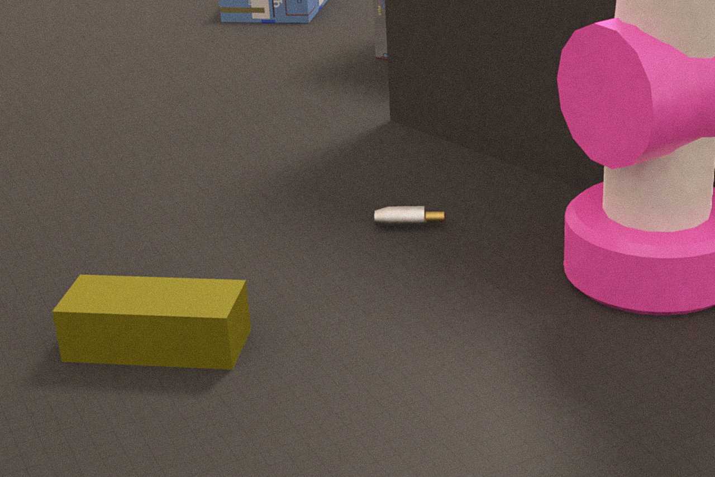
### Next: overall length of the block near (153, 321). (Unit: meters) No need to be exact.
0.09

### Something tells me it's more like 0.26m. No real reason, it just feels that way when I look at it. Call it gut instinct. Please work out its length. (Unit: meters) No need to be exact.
0.09

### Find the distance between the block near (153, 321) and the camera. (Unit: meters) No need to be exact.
0.52

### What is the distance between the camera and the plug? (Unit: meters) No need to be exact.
0.63

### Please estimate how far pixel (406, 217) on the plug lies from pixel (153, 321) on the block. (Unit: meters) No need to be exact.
0.16

